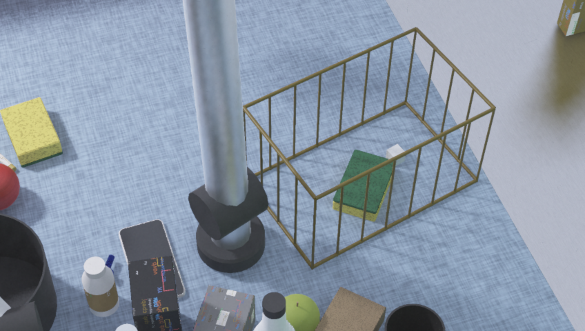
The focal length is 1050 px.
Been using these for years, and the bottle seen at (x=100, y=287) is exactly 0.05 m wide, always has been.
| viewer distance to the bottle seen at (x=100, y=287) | 1.68 m. |
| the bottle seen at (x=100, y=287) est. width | 0.05 m. |
